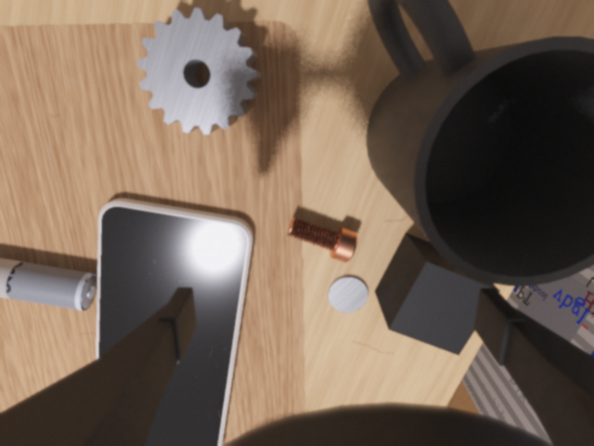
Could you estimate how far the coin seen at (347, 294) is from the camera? 20.9cm
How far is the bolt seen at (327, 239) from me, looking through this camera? 18.9cm
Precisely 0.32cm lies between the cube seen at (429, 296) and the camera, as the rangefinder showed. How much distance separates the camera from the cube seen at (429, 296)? It looks closer to 17.3cm, so I'd double-check that 0.32cm.
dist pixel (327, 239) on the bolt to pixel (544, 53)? 10.9cm
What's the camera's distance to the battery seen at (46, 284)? 19.2cm
